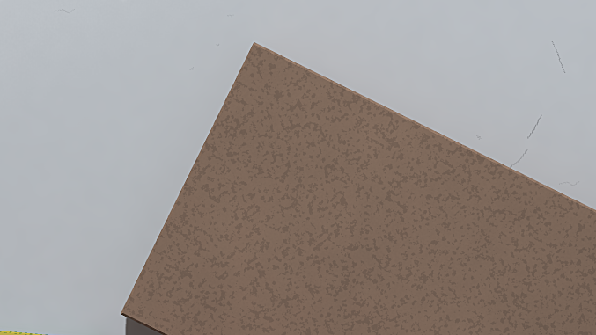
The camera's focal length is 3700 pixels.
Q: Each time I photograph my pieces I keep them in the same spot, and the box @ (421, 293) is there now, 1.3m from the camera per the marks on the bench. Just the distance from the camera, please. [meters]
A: 1.3m
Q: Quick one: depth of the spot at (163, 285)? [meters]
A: 1.3m
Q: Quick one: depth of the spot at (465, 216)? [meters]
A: 1.3m
